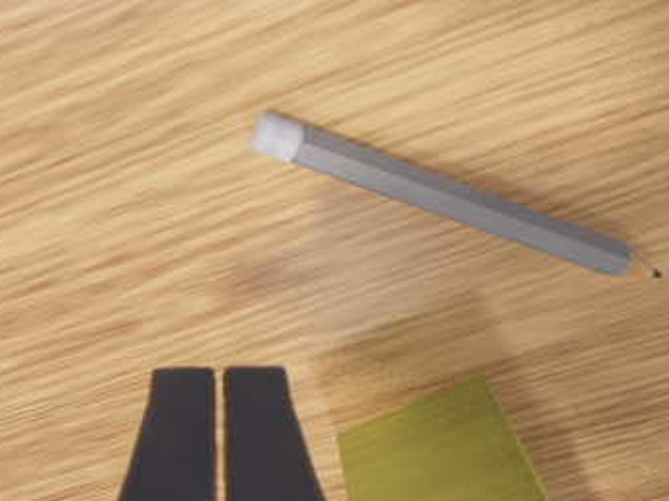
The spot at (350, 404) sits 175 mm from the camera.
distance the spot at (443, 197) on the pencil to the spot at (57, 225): 79 mm.
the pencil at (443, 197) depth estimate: 142 mm.
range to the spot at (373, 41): 132 mm.
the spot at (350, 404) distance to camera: 175 mm.
